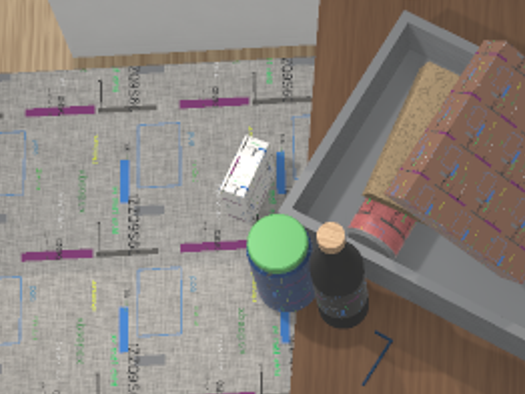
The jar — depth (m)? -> The jar sits about 2.09 m away.
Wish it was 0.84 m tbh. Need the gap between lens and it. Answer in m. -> It's about 2.09 m away.
